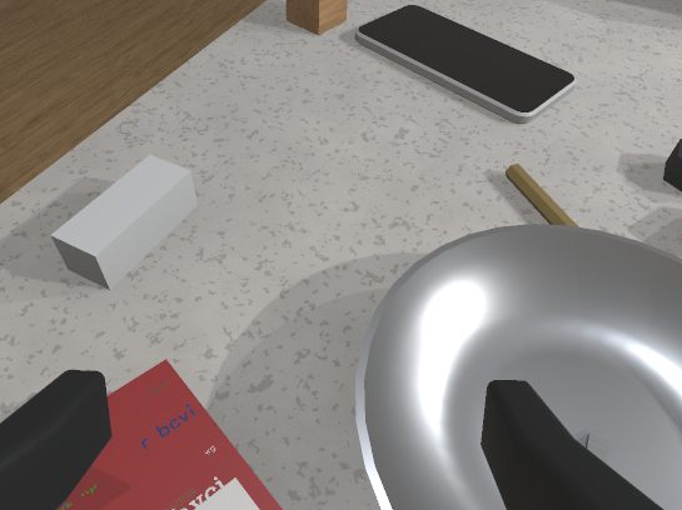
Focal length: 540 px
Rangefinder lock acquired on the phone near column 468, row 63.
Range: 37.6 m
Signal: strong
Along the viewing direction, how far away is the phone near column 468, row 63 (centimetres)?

Roughly 37.6 centimeters. The 37.6 m figure must have the wrong number or unit.

